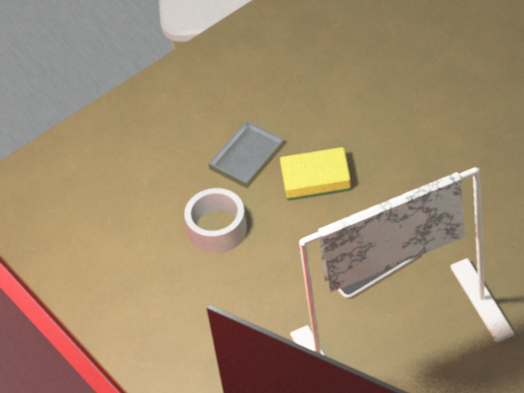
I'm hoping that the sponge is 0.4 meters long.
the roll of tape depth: 4 meters
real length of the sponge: 0.1 meters
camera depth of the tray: 4.1 meters
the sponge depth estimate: 4 meters
